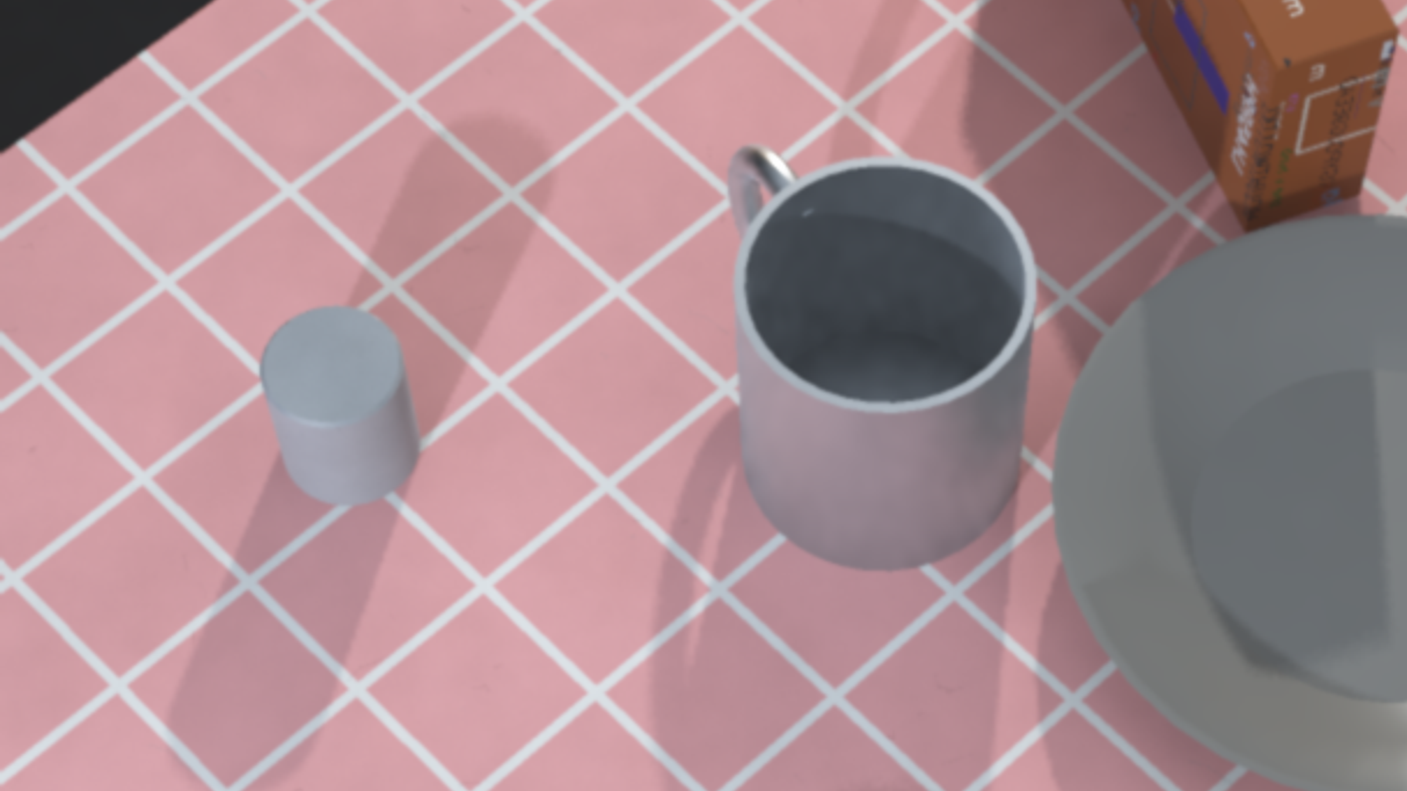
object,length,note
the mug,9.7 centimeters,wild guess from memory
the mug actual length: 12.1 centimeters
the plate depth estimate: 102.1 centimeters
